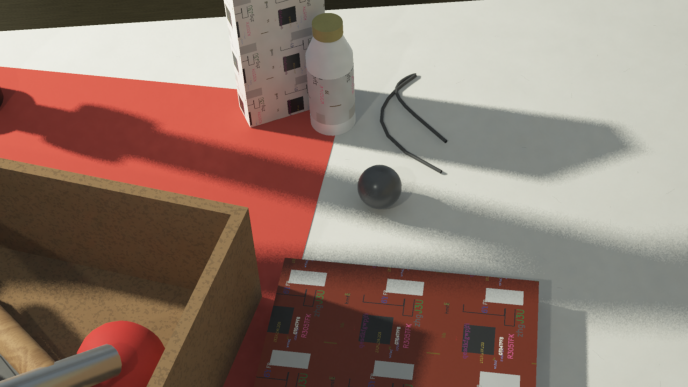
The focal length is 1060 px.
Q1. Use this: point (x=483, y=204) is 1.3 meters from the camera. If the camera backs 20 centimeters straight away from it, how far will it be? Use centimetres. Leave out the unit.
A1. 150

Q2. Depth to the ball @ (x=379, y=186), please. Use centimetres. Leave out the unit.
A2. 126.2

